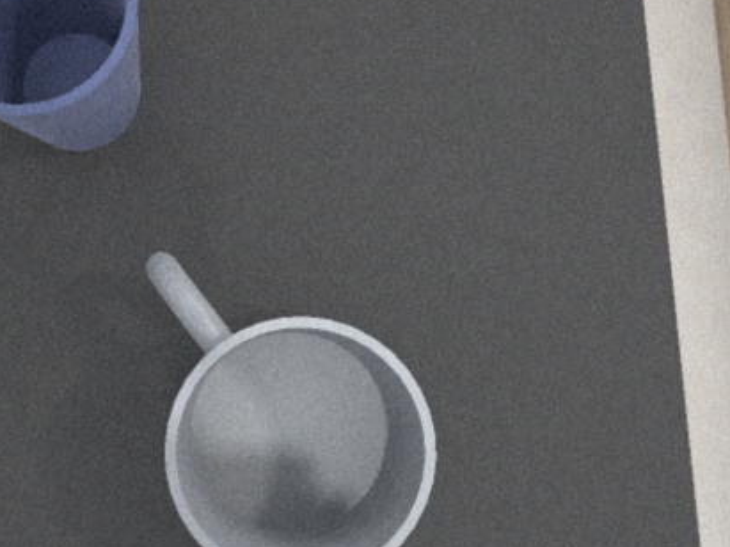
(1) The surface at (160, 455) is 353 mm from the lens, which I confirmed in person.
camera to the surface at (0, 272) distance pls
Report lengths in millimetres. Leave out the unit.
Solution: 351
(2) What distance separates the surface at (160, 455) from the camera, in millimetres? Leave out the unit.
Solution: 353
